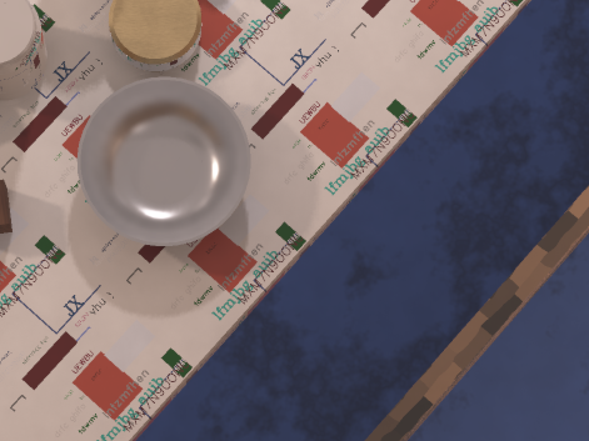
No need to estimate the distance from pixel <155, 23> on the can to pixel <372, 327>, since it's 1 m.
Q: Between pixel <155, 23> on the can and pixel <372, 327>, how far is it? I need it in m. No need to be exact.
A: 1
